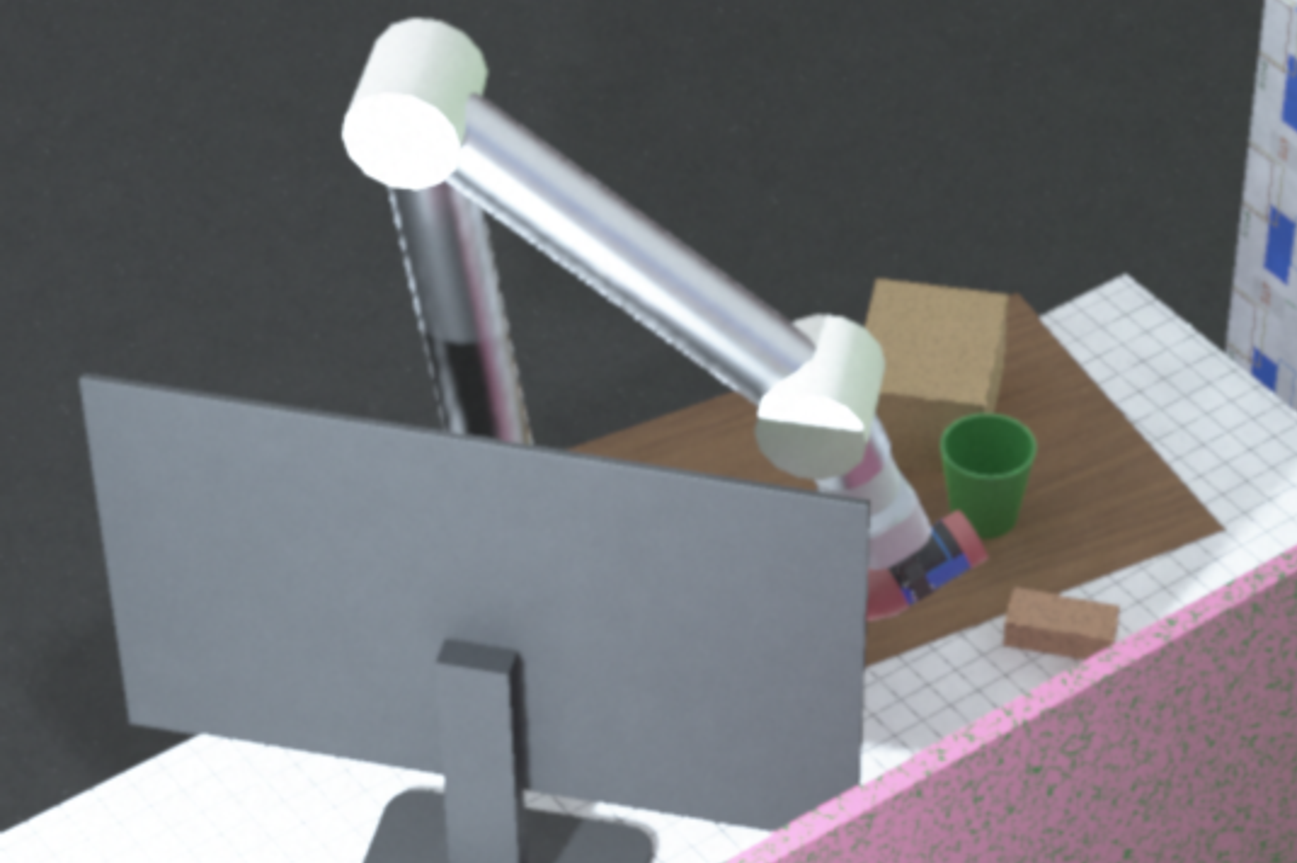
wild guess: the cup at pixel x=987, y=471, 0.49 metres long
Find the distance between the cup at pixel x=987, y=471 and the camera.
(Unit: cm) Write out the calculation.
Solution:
Real size ≈ 10.6 cm
Edge pixels: (987, 415), (987, 539)
Apparent size = 539 − 415 = 124 px
Focal length ≈ 4080 px
Depth = focal length × real size ÷ apparent size = 4080 × 10.6 ÷ 124 = 348.8 cm
